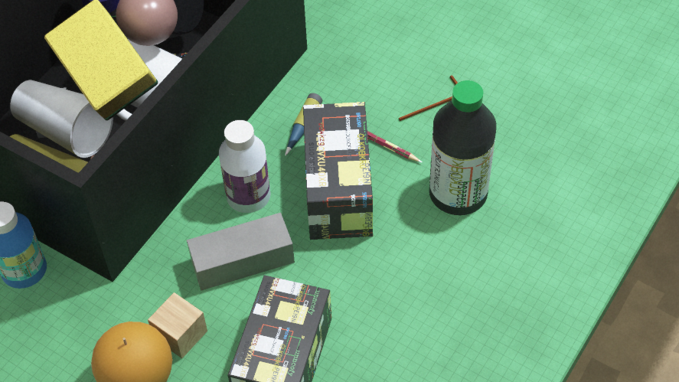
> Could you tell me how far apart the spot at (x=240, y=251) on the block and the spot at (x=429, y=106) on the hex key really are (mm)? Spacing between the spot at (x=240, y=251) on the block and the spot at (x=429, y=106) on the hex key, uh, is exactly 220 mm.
It comes to 220 mm.
